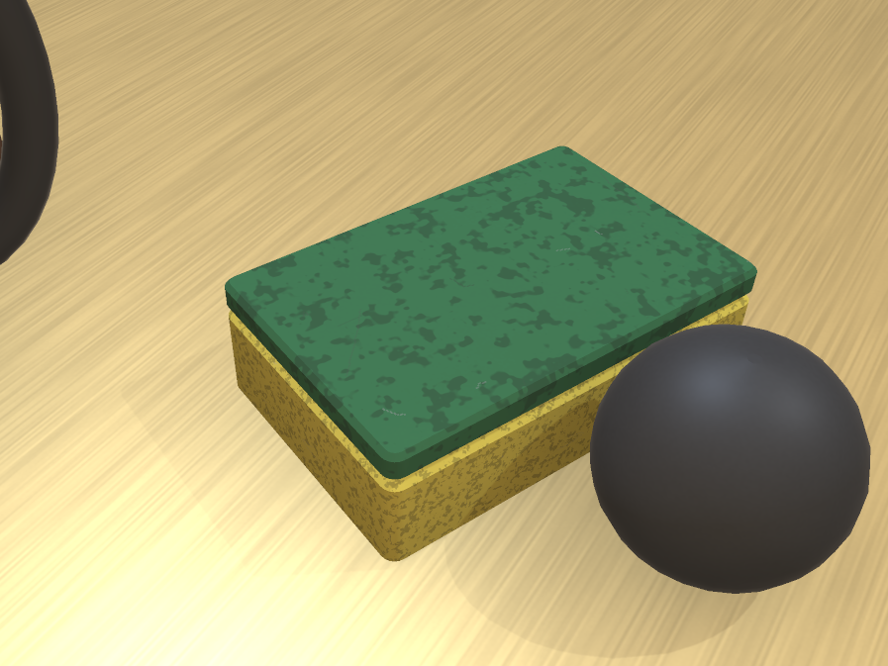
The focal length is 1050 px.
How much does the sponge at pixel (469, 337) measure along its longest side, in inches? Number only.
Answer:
3.5
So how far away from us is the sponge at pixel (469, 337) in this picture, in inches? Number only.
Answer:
7.2
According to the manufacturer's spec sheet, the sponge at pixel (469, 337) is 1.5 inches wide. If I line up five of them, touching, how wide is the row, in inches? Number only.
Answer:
7.5
